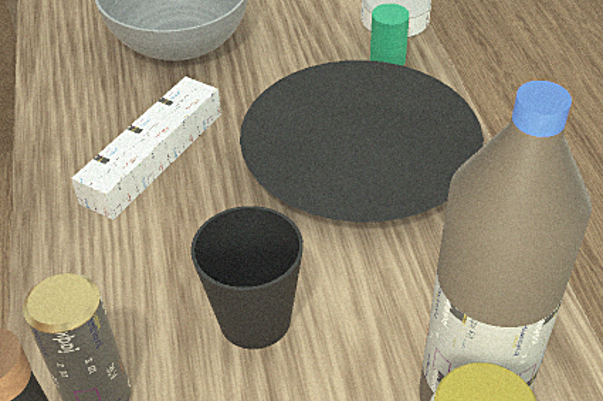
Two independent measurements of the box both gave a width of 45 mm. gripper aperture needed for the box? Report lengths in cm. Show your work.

Physical size = 4.5 cm, as given
So the width is 4.5 cm.
